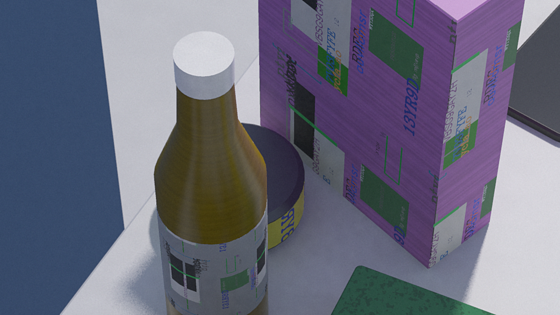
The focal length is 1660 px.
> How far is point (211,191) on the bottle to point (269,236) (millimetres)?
~156 millimetres.
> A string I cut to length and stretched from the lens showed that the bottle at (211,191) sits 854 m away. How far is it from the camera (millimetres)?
Roughly 854 millimetres. The 854 m figure must have the wrong number or unit.
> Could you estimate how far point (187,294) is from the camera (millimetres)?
~921 millimetres.
